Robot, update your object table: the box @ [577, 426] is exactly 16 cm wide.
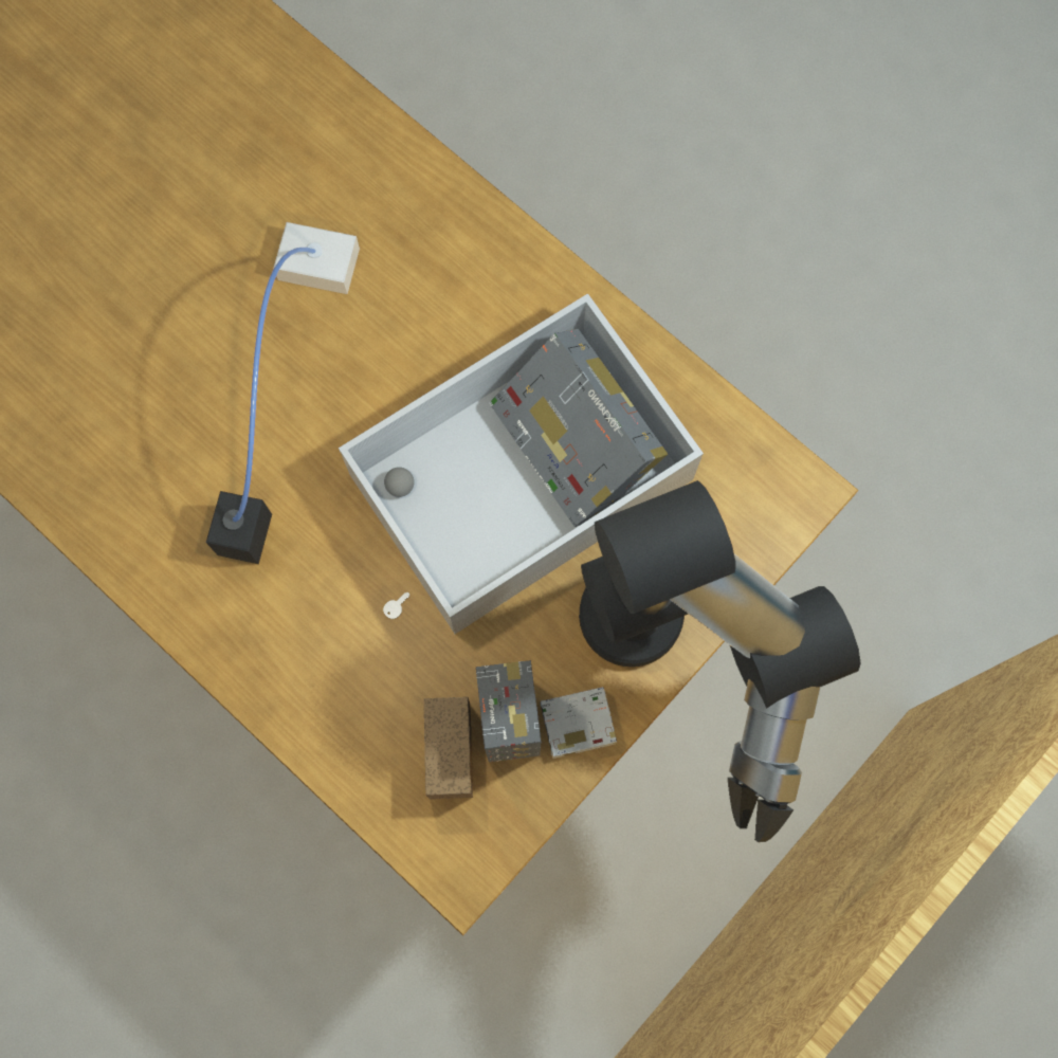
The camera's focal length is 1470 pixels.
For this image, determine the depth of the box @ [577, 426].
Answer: The camera is 189 cm from the box @ [577, 426].
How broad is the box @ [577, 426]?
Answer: Using the given value, 16 cm.
